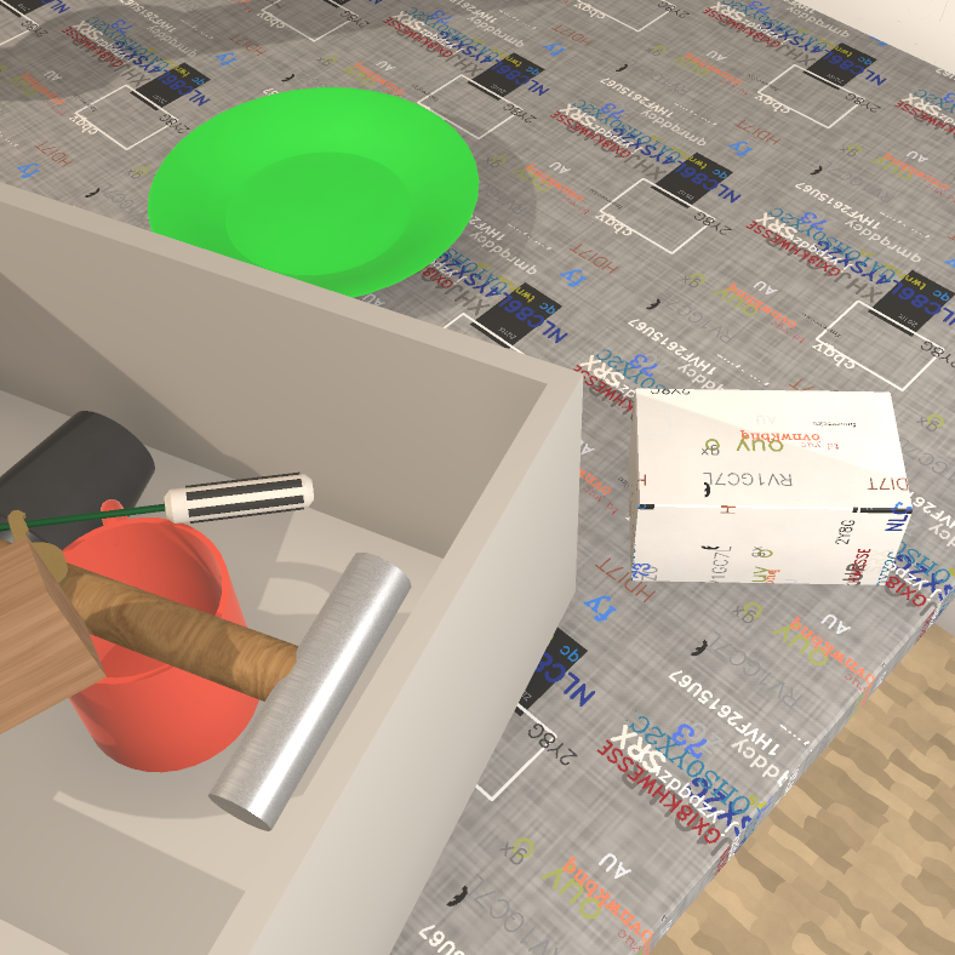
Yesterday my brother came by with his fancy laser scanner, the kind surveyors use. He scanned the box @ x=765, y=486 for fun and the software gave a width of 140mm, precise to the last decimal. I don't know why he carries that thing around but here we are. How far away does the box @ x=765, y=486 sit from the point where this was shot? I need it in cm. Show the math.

Actual size ≈ 14.0 cm (from the question)
Edges: (629, 484), (907, 488)
Size in pixels = √((907 - 629)² + (488 - 484)²) = 278 px
Focal length ≈ 1300 px
Distance from the camera = focal length · actual size / size in pixels = 1300 · 14.0 / 278 = 65.5 cm
